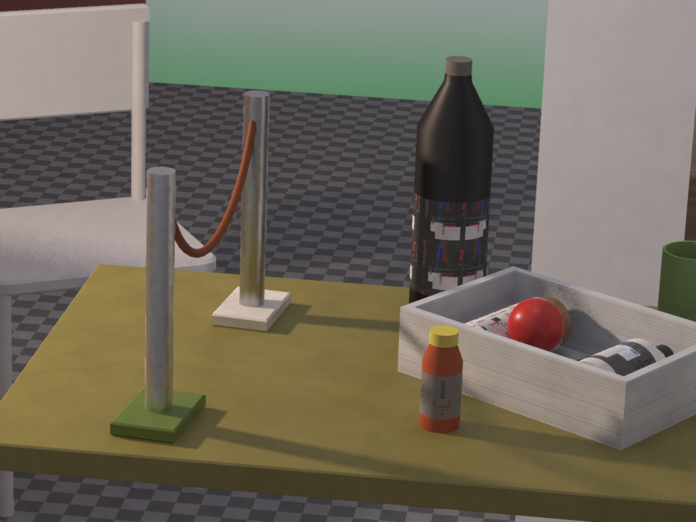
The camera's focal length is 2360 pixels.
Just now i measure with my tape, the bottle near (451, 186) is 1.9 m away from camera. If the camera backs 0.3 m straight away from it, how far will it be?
2.2 m
